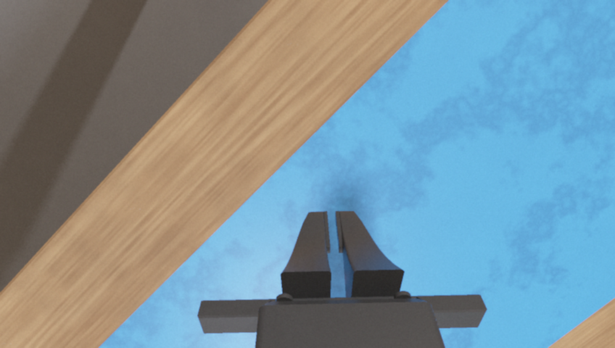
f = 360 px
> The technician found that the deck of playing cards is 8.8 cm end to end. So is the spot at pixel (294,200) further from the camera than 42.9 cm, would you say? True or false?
false
